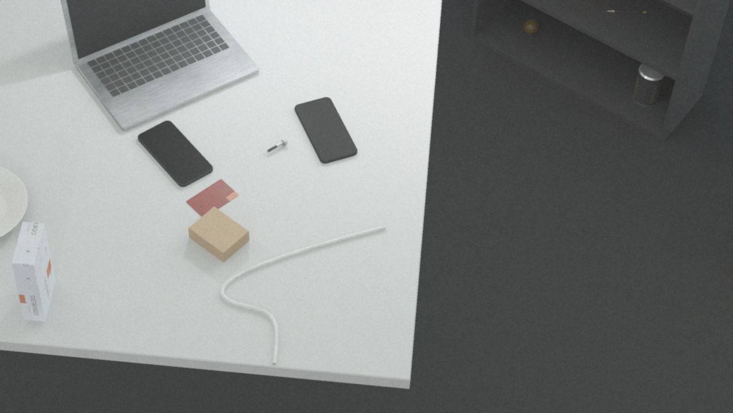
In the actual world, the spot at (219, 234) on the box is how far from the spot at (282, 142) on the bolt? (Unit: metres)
roughly 0.27 m

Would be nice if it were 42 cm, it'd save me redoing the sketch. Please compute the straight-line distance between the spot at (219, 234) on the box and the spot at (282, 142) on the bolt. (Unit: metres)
About 0.27 m, straight-line.

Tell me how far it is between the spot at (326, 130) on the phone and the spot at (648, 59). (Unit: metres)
It comes to 1.38 m.

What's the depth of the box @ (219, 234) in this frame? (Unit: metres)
I'd estimate 2.84 m.

